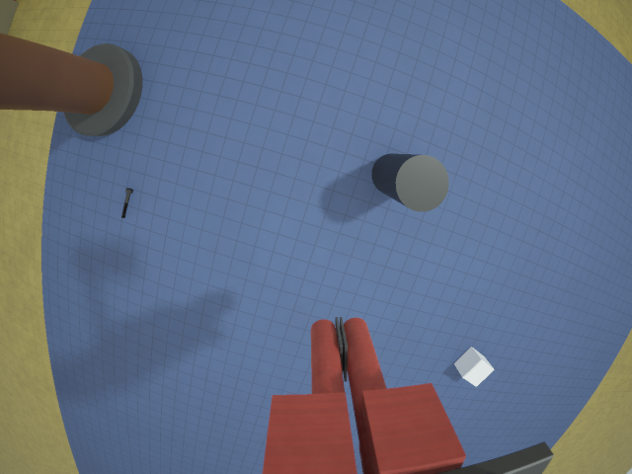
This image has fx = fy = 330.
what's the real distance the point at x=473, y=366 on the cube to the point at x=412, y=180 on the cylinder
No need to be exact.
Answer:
9 inches
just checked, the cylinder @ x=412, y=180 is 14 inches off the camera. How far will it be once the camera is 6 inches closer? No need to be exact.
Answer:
8 inches
